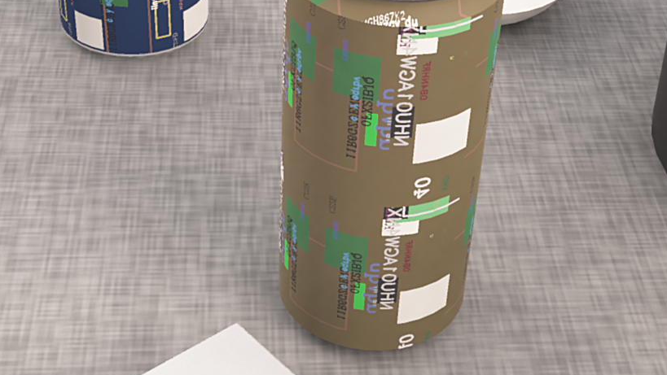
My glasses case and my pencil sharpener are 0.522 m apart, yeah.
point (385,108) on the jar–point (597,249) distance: 0.152 m
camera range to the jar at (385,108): 0.386 m
